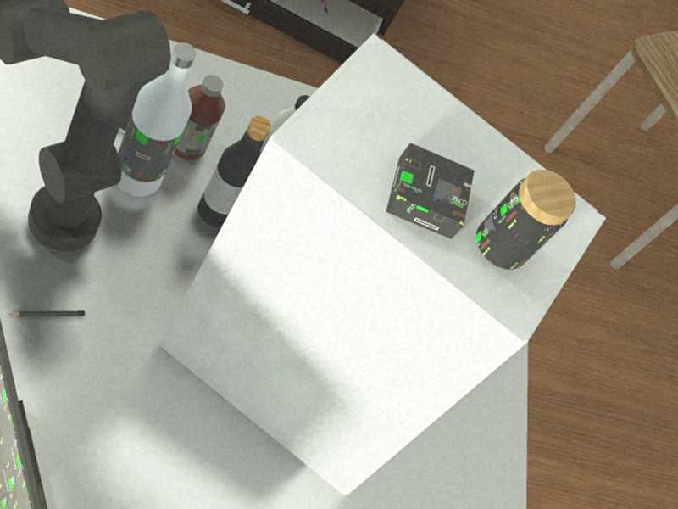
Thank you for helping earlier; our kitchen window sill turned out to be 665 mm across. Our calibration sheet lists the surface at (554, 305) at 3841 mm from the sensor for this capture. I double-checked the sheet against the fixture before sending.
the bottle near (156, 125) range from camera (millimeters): 2051
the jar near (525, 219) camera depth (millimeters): 1484
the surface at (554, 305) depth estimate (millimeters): 3841
